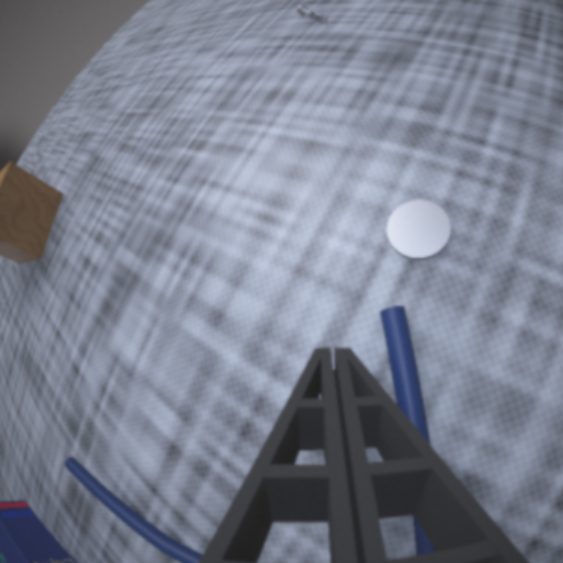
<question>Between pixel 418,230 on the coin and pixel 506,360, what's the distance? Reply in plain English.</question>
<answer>The direct distance between pixel 418,230 on the coin and pixel 506,360 works out to 1.6 in.</answer>
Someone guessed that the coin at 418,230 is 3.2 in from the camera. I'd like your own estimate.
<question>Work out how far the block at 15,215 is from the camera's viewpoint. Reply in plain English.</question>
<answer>The block at 15,215 has a depth from the camera of 6.6 in.</answer>
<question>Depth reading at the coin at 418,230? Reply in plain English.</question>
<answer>The distance from the camera to the coin at 418,230 is 3.4 in.</answer>
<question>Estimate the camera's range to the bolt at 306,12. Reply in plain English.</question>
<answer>The camera is separated from the bolt at 306,12 by 5.7 in.</answer>
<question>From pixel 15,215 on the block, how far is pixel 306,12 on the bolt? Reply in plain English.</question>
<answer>Taking depth into account, pixel 15,215 on the block and pixel 306,12 on the bolt are 8.1 in apart.</answer>
